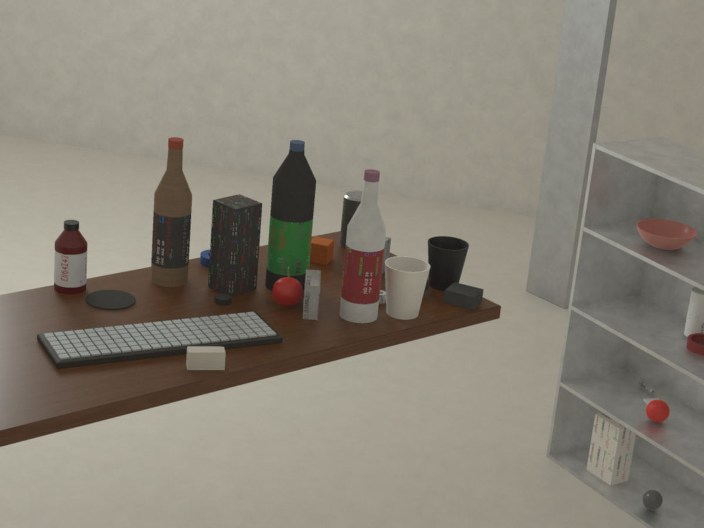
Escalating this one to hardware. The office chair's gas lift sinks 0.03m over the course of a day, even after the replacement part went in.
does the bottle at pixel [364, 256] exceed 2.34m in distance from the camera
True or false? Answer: true
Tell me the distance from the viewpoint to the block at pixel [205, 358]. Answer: The block at pixel [205, 358] has a depth from the camera of 2.62m.
